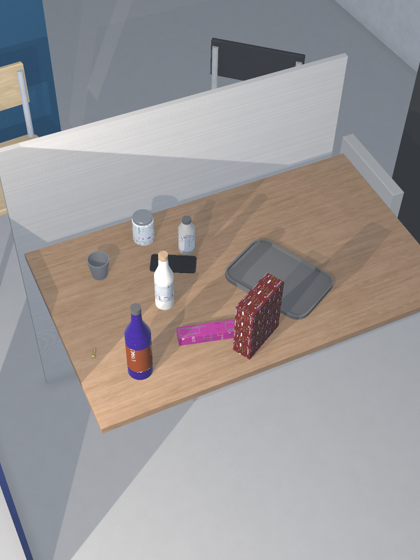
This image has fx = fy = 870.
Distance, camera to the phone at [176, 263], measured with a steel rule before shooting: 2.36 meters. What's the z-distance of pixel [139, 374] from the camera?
The depth is 2.1 meters.
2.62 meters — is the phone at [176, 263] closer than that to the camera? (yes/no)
Yes.
